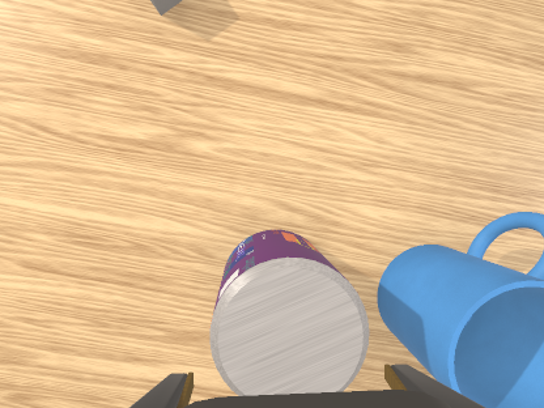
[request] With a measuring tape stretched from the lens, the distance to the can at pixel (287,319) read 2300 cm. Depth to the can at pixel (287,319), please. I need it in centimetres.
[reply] It looks closer to 18.1 cm, so I'd double-check that 2300 cm.
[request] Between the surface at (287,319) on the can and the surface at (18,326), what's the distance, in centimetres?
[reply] roughly 21.4 cm
